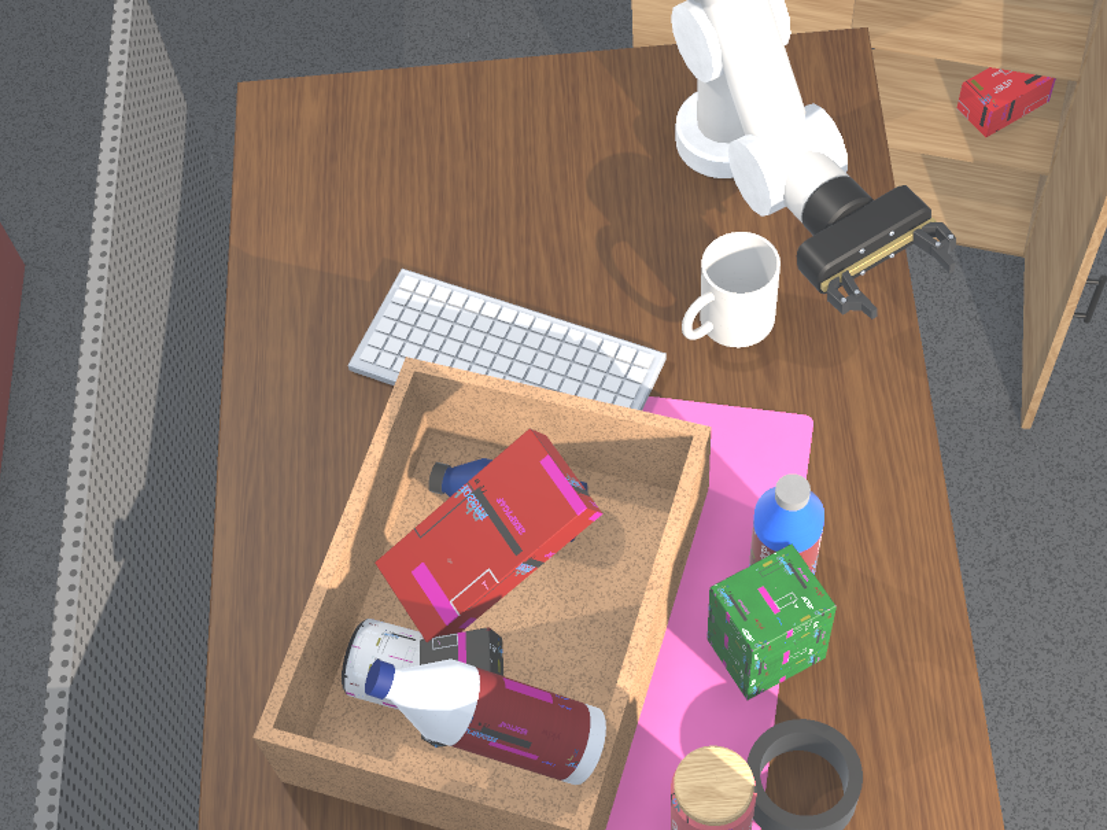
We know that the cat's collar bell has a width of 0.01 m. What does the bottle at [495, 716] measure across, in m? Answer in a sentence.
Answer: The width across the bottle at [495, 716] works out to 0.07 m.
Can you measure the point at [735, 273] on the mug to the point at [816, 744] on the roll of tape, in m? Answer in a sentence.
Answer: Taking depth into account, the point at [735, 273] on the mug and the point at [816, 744] on the roll of tape are 0.51 m apart.
